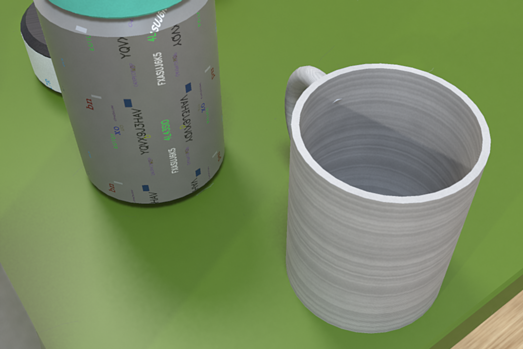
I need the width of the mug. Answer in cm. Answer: 7.4 cm
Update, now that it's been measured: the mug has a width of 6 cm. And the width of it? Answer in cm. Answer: 6 cm
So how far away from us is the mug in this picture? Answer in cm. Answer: 25.4 cm
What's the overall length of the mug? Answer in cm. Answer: 9.6 cm
